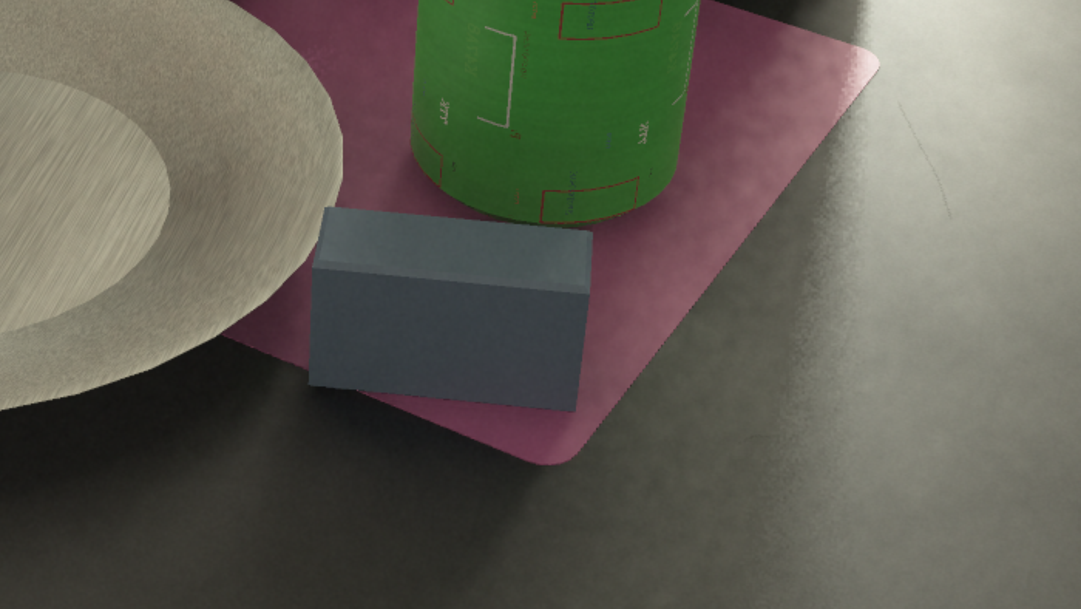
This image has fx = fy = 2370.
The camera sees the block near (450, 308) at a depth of 592 mm.
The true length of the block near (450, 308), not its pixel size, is 69 mm.
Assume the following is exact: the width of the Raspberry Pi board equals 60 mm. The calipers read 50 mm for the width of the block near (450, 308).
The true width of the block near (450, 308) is 50 mm.
